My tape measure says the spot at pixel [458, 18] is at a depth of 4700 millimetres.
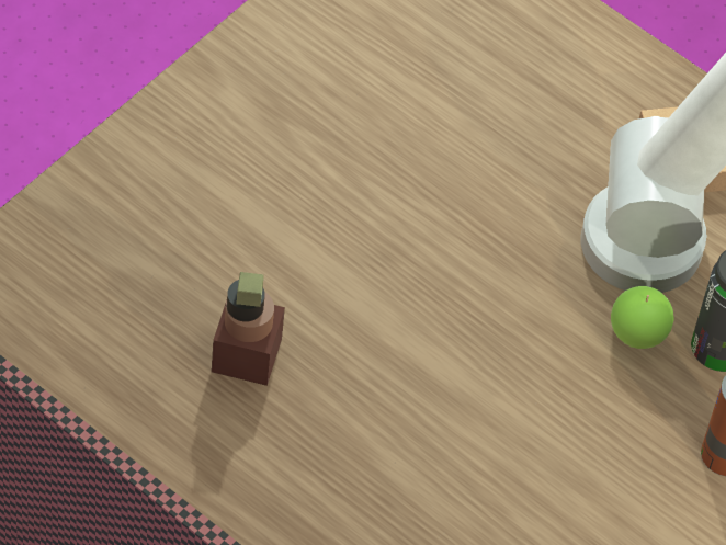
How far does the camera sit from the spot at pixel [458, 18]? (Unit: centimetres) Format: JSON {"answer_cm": 470}
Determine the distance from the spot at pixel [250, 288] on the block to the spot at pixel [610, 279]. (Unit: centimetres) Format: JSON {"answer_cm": 58}
